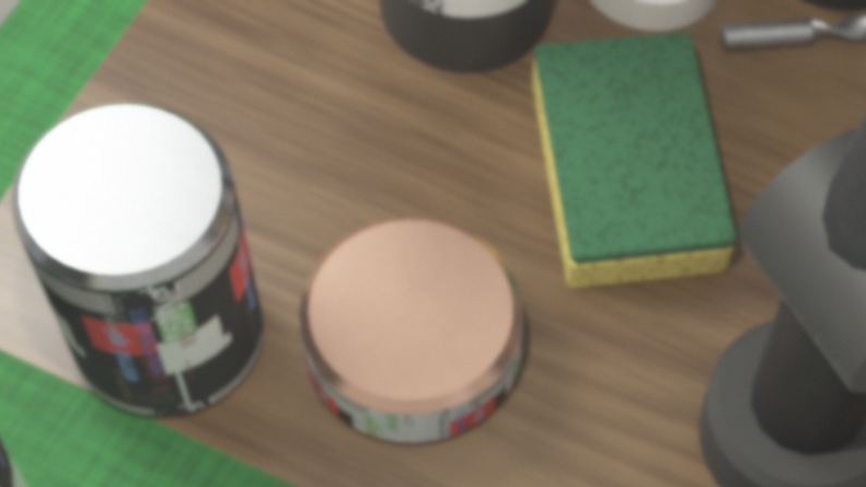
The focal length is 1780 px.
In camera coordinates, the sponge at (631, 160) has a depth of 72 cm.
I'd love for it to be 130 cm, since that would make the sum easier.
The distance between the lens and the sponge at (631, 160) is 72 cm.
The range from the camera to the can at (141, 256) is 59 cm.
